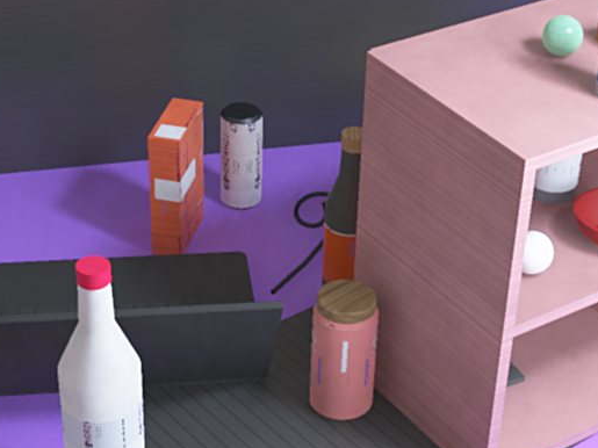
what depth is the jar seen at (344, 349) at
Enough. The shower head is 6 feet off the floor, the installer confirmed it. 5.2 feet
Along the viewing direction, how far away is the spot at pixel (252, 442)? 5.3 feet
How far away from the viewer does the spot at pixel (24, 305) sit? 5.9 feet
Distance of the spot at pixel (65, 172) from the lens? 6.8 feet
